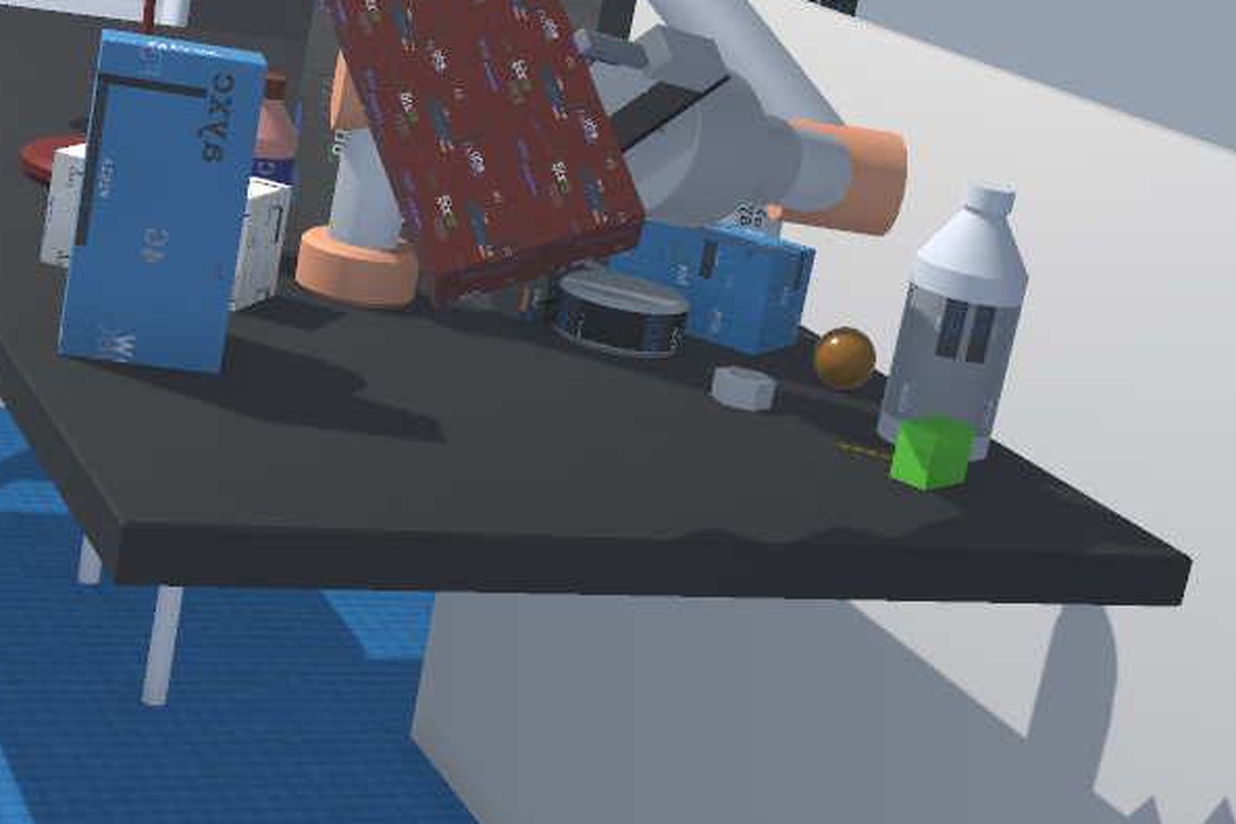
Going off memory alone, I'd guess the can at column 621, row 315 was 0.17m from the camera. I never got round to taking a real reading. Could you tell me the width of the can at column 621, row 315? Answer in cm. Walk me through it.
Distance ≈ 151.7 cm
Edges: (555, 301), (684, 327)
Apparent size = √((684 - 555)² + (327 - 301)²) = 132 px
Focal length ≈ 2400 px
Physical size = distance × apparent size / focal length = 151.7 × 132 / 2400 = 8.3 cm
